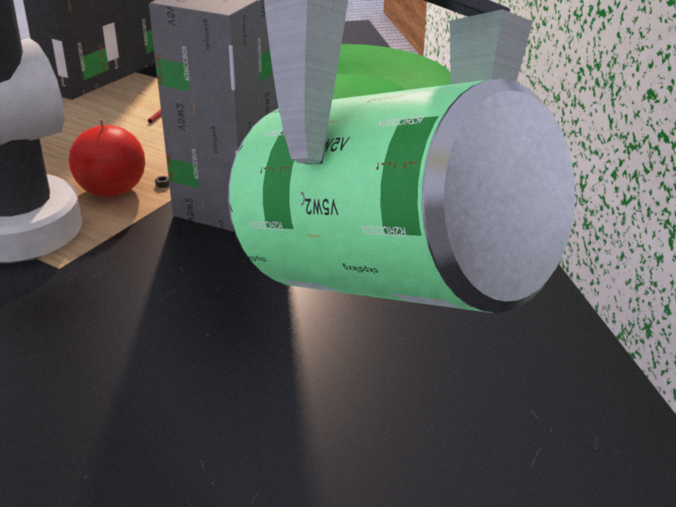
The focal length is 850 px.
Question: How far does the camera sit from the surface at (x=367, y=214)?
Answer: The z-distance from the camera to the surface at (x=367, y=214) is 264 mm.

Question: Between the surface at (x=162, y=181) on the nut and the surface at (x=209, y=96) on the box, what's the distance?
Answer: A straight line from the surface at (x=162, y=181) on the nut to the surface at (x=209, y=96) on the box would be 157 mm long.

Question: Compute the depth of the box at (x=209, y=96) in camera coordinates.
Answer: The camera sees the box at (x=209, y=96) at a depth of 701 mm.

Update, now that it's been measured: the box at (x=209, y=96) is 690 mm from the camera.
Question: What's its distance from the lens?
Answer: Along the camera's viewing axis, the box at (x=209, y=96) is 690 mm out.

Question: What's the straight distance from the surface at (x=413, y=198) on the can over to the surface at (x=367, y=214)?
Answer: Measured point to point, the surface at (x=413, y=198) on the can and the surface at (x=367, y=214) are 21 mm apart.

